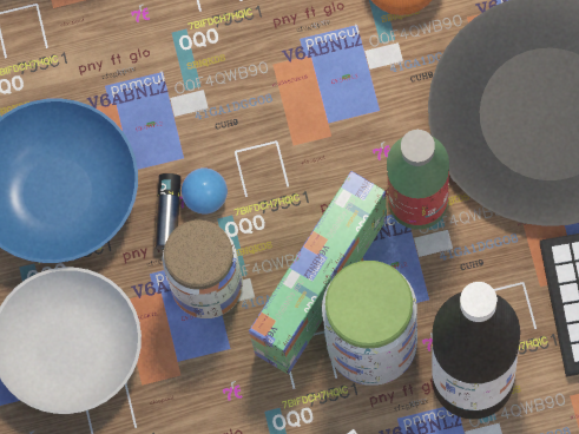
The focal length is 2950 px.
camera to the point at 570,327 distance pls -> 2.71 metres.
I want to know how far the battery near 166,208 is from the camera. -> 2.75 metres.
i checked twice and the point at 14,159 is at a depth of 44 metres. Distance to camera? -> I think there's been a mix-up: it looks like 2.78 metres, not 44 metres.
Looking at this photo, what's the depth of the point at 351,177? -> 2.67 metres.
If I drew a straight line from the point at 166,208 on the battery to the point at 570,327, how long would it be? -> 0.39 metres.
